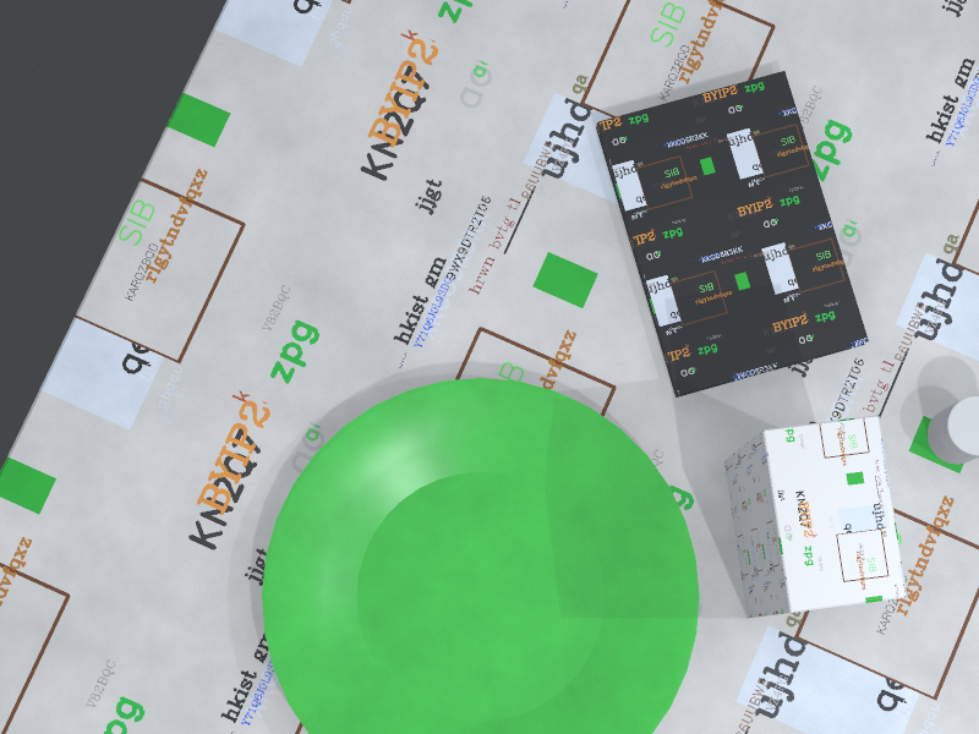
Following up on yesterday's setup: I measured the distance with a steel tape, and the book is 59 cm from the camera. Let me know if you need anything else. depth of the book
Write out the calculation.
Distance from the camera = 59.0 cm (your figure)
There's nothing to calculate: the depth is 59.0 cm.
